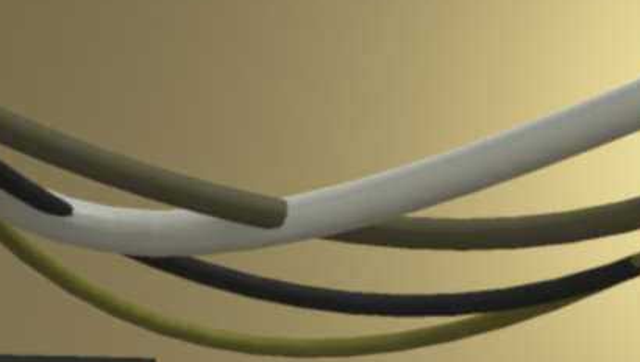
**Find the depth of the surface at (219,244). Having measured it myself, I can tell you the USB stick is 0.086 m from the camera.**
0.684 m

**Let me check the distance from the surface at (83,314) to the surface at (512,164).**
0.283 m

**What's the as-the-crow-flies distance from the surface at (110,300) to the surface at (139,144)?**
0.218 m

